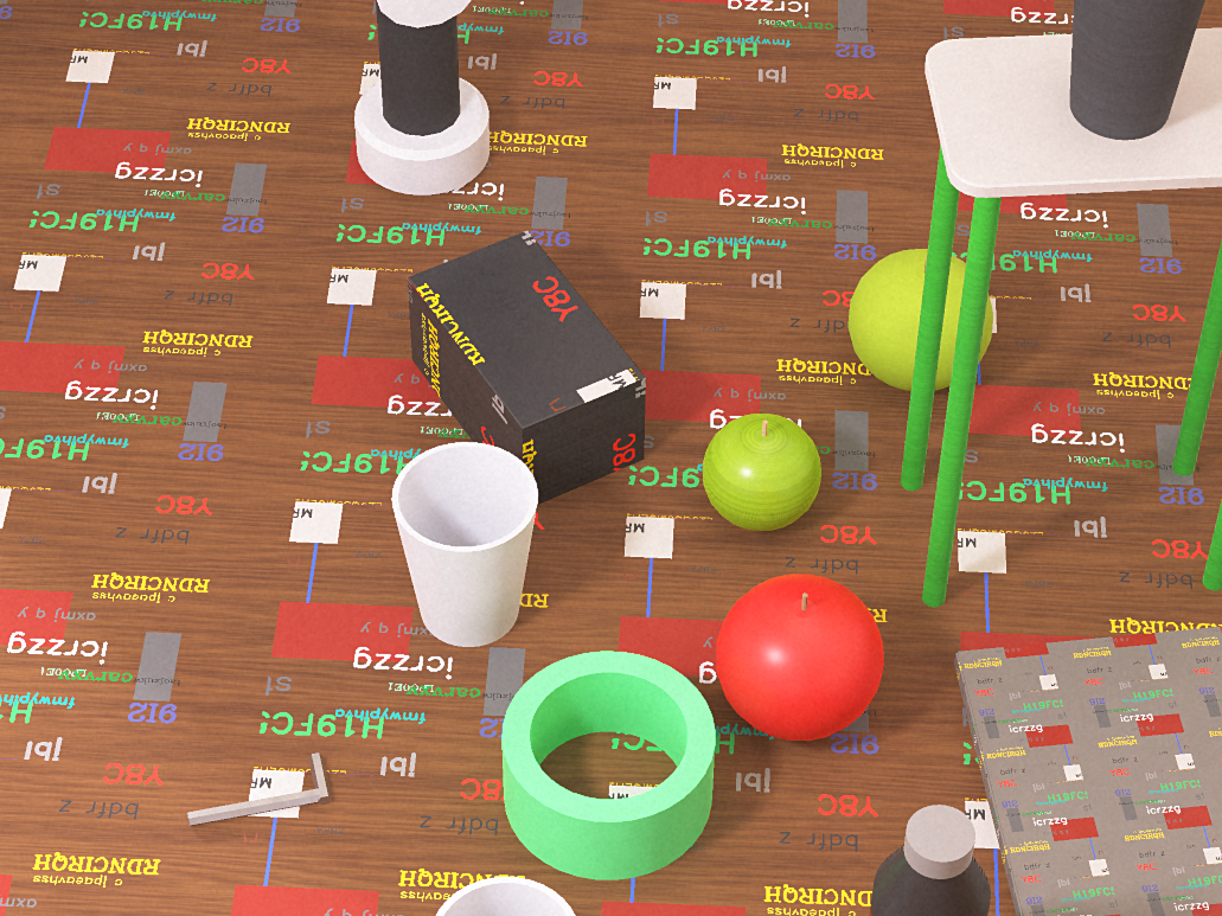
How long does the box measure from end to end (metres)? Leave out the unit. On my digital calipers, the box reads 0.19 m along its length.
0.19
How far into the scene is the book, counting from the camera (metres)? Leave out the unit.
1.98
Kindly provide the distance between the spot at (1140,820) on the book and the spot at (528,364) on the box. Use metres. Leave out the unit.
0.52
